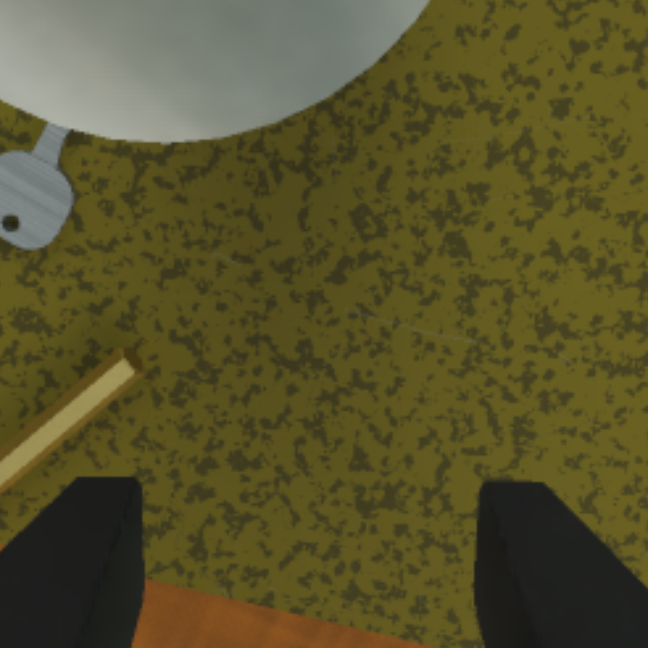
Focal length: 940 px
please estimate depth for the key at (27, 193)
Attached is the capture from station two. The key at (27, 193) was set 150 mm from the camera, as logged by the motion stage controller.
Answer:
150 mm.
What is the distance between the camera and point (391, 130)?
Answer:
146 mm.
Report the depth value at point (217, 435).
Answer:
165 mm.
